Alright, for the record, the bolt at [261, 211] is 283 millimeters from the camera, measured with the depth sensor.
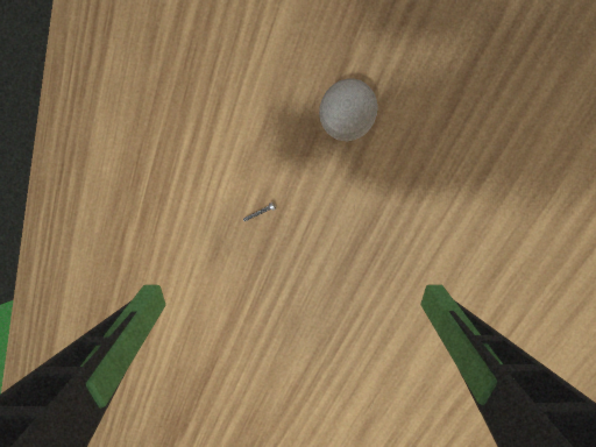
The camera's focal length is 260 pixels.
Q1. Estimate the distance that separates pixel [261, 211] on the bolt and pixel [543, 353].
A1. In the real scene, pixel [261, 211] on the bolt and pixel [543, 353] are separated by 318 millimeters, point to point.

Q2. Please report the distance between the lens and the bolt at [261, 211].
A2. Measured from the camera, the bolt at [261, 211] is 283 millimeters away.

